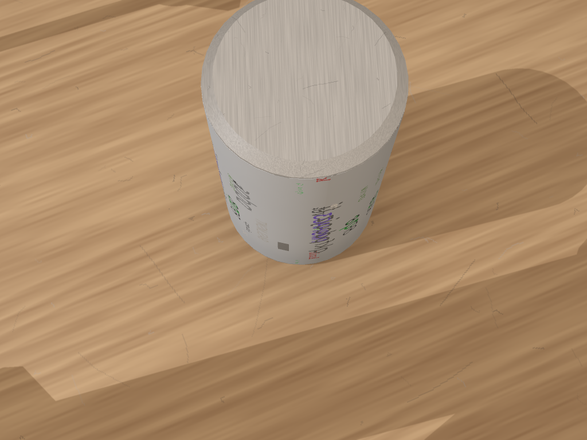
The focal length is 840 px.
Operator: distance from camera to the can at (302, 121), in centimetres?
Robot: approximately 25.7 cm
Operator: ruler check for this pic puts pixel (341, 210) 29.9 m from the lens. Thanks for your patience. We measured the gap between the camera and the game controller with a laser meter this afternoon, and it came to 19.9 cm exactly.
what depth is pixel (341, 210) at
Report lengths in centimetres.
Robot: It looks closer to 29.9 cm, so I'd double-check that 29.9 m.
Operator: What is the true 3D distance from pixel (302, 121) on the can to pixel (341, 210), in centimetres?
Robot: approximately 5.2 cm
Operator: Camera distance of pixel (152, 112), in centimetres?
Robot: approximately 39 cm
